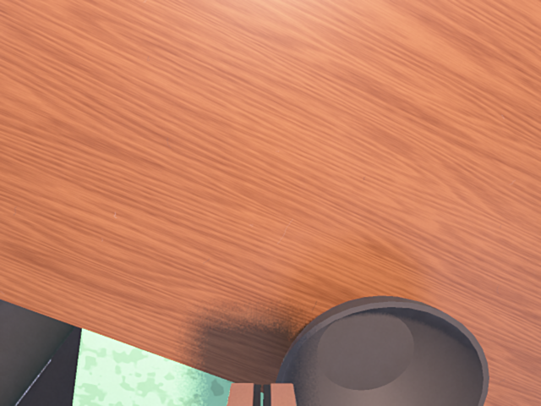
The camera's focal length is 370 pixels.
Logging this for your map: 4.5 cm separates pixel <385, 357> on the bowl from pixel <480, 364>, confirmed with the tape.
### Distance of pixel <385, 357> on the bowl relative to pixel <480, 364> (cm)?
4.5 cm

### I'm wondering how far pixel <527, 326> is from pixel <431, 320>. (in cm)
6.1 cm

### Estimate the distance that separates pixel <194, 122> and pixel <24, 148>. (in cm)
7.4 cm

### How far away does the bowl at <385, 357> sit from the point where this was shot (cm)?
19.1 cm

